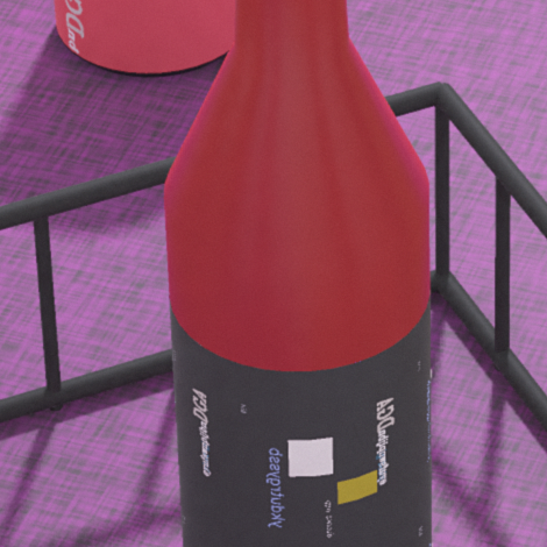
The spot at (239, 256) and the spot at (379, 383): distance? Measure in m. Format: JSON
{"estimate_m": 0.063}
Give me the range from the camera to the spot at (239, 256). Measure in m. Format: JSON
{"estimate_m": 1.188}
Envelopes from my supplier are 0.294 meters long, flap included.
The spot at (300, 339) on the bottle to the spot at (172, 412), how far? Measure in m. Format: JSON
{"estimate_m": 0.233}
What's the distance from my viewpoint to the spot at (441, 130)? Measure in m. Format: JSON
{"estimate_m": 1.43}
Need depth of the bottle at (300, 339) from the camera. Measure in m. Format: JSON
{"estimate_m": 1.201}
